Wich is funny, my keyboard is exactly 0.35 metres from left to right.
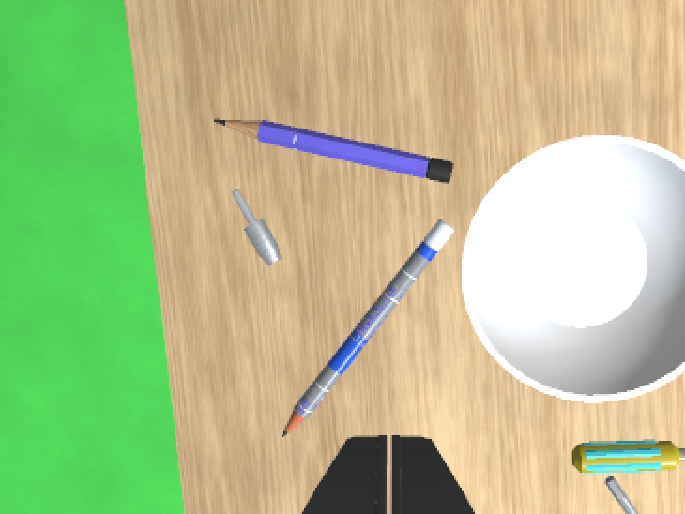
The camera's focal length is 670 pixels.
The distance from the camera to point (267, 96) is 0.319 metres.
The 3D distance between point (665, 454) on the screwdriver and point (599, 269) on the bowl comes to 0.09 metres.
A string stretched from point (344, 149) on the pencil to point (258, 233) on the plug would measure 0.056 metres.
